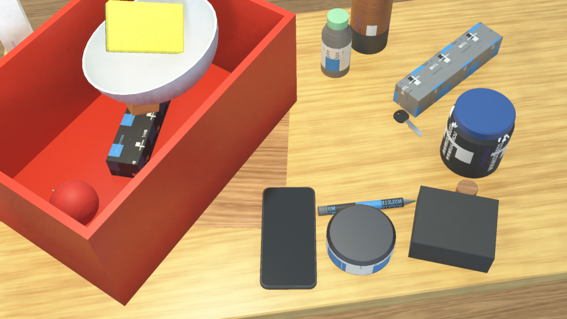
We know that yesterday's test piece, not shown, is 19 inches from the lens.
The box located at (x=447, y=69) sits 38 inches from the camera.
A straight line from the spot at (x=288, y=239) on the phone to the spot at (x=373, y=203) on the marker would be 5 inches long.
